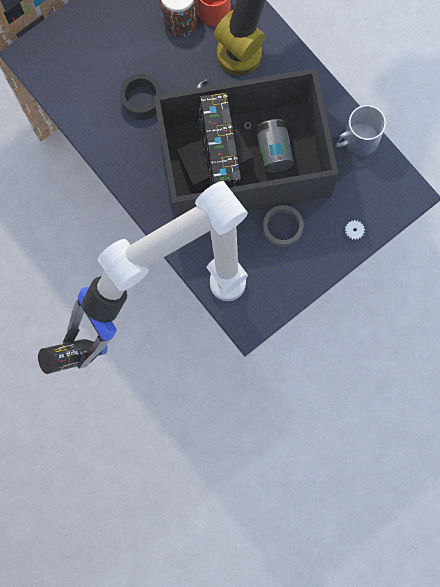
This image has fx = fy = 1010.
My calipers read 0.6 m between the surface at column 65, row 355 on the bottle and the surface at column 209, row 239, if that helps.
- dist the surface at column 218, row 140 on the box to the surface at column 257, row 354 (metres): 0.9
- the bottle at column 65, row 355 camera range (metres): 2
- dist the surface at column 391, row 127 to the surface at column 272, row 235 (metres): 0.9
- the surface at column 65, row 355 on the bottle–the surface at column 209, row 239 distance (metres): 0.6
